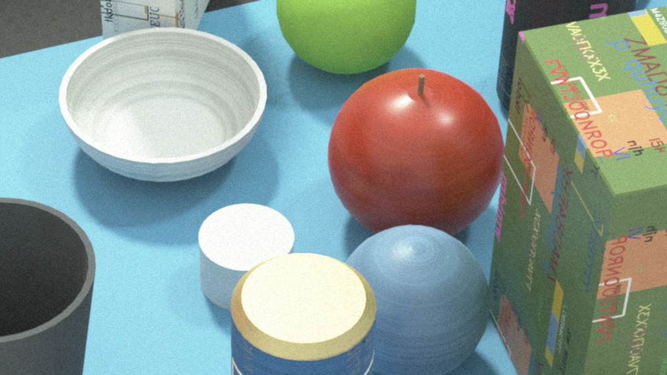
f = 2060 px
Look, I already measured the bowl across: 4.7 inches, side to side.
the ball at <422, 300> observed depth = 41.2 inches
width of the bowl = 4.7 inches
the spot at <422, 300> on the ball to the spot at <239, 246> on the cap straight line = 5 inches
